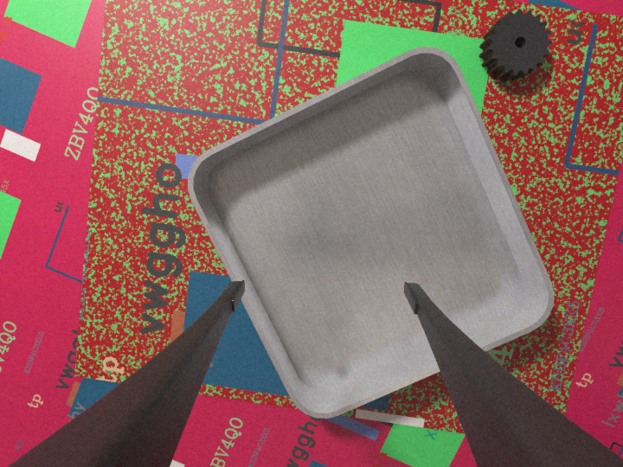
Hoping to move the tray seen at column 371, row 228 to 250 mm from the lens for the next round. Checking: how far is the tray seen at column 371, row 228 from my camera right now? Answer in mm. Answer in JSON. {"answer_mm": 228}
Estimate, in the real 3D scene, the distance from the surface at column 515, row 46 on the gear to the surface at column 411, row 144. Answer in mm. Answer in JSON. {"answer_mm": 78}
